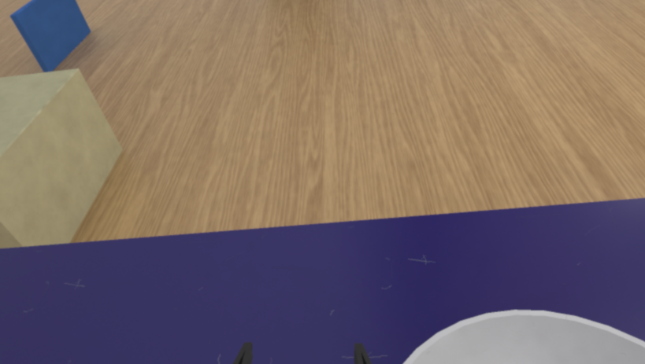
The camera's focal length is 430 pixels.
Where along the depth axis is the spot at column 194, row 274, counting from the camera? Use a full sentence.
The distance from the camera to the spot at column 194, row 274 is 13.3 in.
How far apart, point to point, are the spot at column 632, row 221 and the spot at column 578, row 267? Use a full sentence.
Measured point to point, the spot at column 632, row 221 and the spot at column 578, row 267 are 2.6 in apart.
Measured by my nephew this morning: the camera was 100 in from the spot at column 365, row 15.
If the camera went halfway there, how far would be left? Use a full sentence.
Going by the figure you gave, it's 50 in.
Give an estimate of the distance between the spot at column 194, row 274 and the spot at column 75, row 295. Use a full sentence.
In the real scene, the spot at column 194, row 274 and the spot at column 75, row 295 are separated by 3.7 in, point to point.
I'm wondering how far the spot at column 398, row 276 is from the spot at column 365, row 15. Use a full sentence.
The distance from the spot at column 365, row 15 to the spot at column 398, row 276 is 97.2 in.
